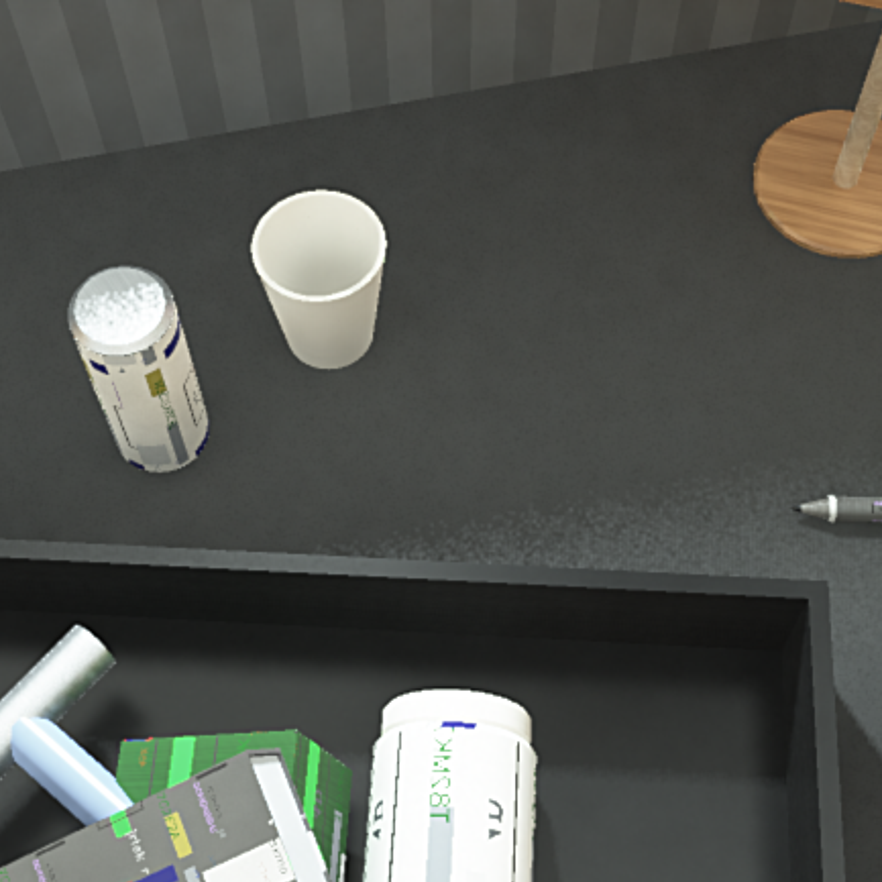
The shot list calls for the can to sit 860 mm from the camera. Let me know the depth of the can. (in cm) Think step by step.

Actual span ≈ 5.1 cm
Edge pixels: (93, 385), (188, 353)
Apparent span = √((188 − 93)² + (385 − 353)²) = 100 px
Focal length ≈ 1570 px
Depth = focal length × actual span ÷ apparent span = 1570 × 5.1 ÷ 100 = 80.1 cm
